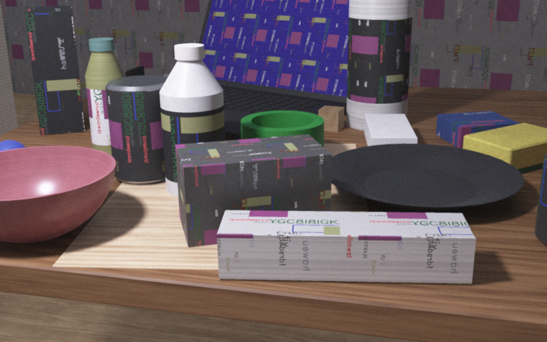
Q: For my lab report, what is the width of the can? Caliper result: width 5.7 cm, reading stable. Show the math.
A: Actual size = 5.7 cm (your figure)
So the width is 5.7 cm.
